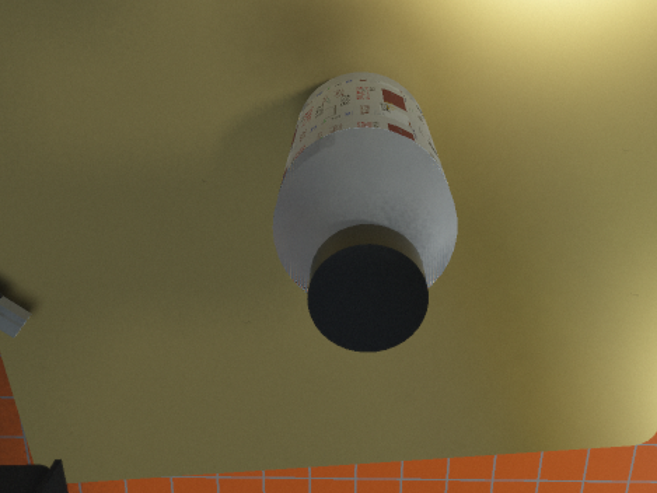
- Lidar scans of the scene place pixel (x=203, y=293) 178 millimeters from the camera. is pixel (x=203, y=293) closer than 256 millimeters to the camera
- yes
